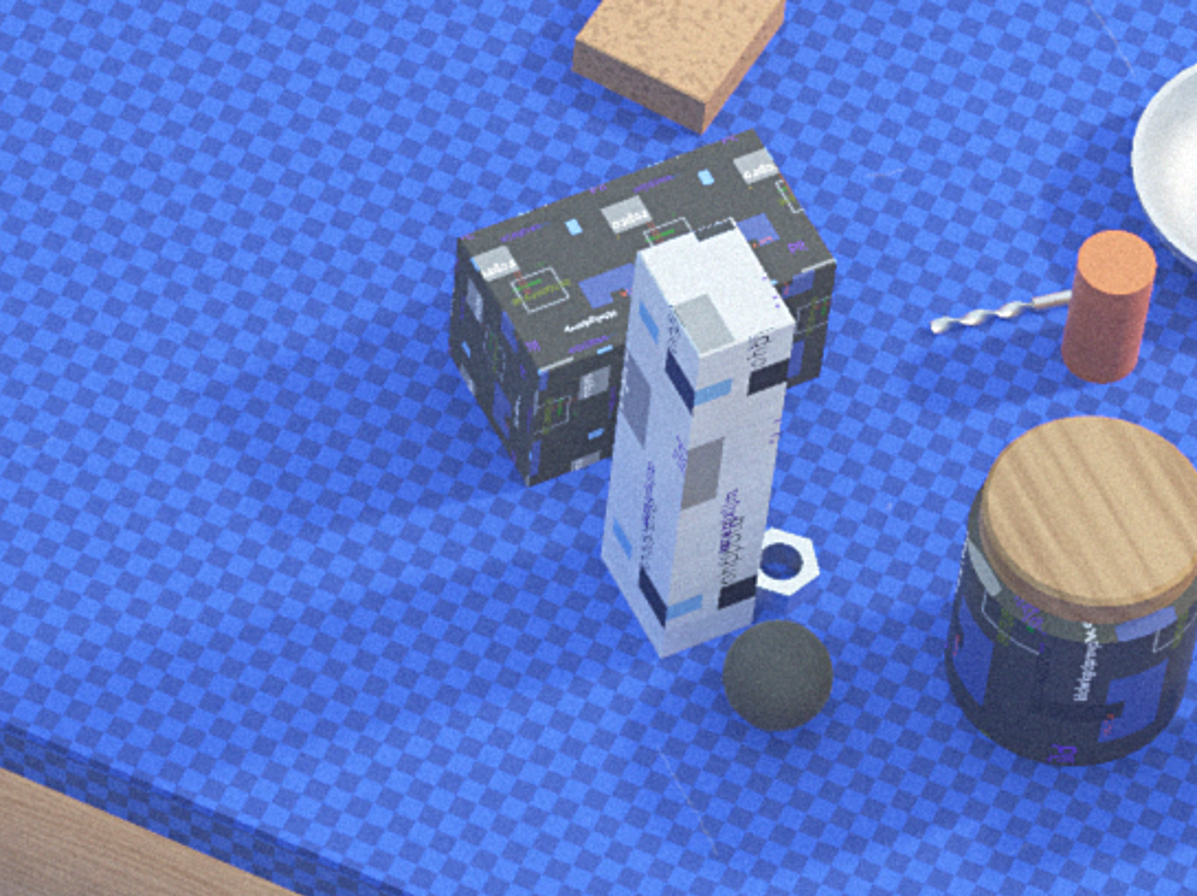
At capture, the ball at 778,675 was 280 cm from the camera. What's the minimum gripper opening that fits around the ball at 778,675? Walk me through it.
Depth = 280.0 cm (your figure)
Edge pixels: (723, 675), (833, 675)
Size in the image = 833 - 723 = 110 px
Focal length ≈ 9090 px
True size = depth · size in the image / focal length = 280.0 · 110 / 9090 = 3.4 cm
